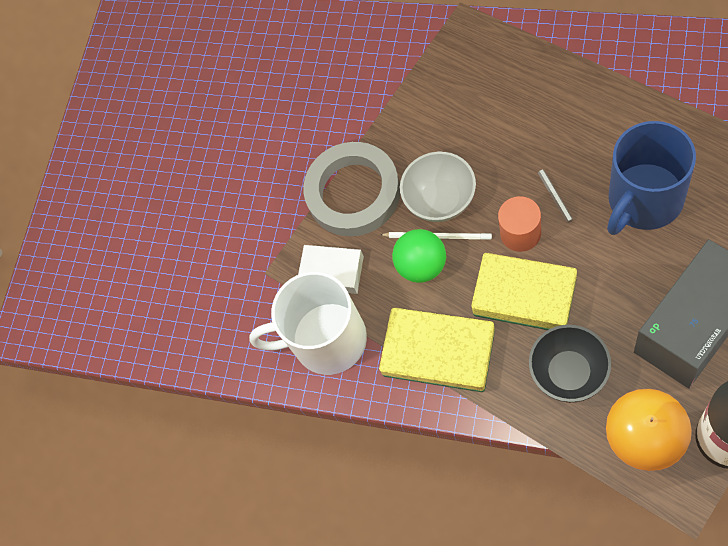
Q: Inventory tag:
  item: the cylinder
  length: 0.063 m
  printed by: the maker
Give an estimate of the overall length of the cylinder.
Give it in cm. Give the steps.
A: Real span = 6.3 cm (from the question)
There's nothing to calculate: the length is 6.3 cm.
